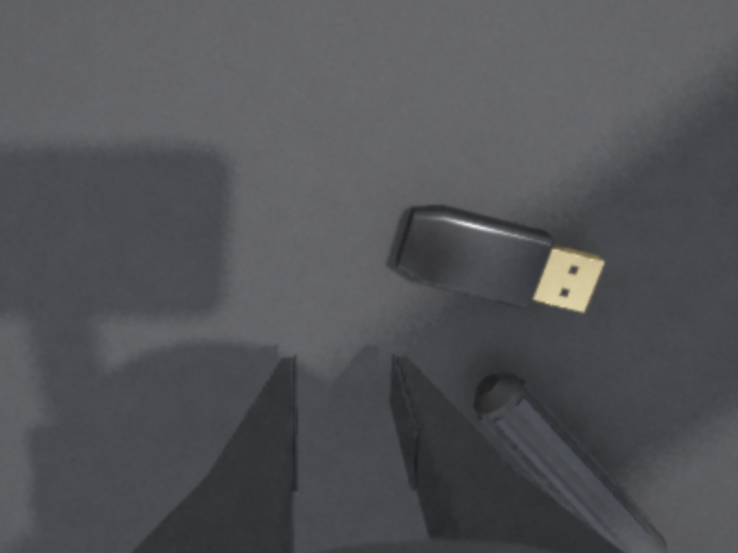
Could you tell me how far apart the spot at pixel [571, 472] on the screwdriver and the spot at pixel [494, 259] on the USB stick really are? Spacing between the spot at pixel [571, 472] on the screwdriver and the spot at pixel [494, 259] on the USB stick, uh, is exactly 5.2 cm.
5.2 cm
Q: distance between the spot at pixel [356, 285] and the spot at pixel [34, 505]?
10.2 cm
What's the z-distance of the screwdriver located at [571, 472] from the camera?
16.4 cm
